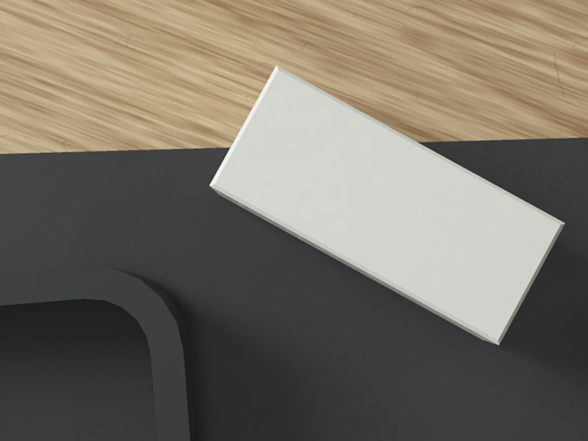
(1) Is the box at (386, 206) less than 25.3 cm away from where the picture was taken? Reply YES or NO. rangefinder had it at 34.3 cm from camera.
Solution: NO
